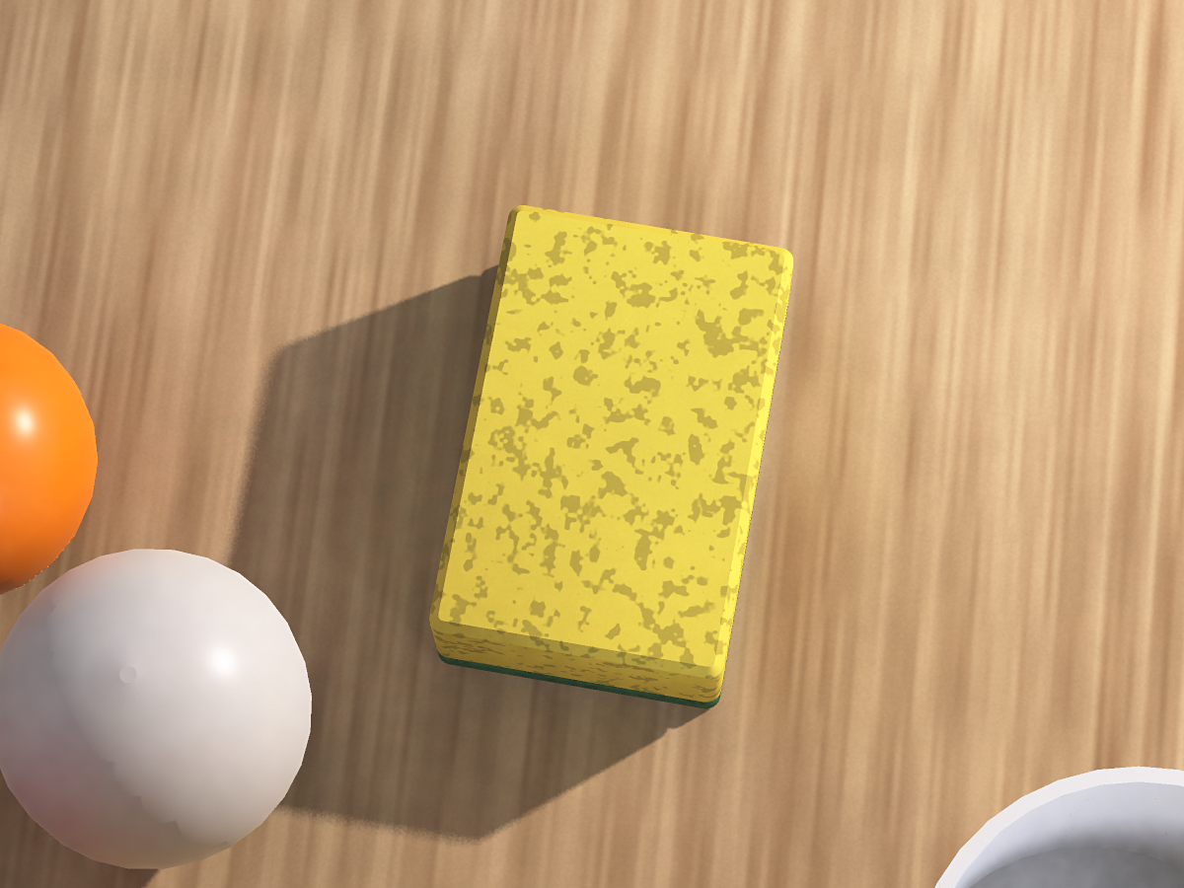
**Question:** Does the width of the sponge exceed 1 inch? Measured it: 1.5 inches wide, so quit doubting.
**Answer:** Yes

